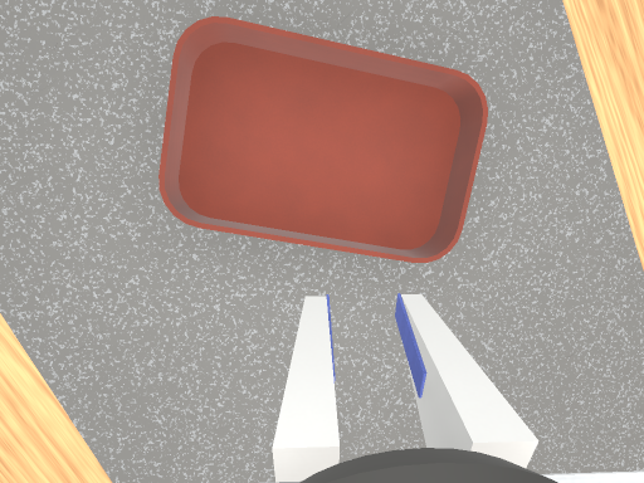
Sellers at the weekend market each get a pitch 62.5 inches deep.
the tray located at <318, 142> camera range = 7.8 inches
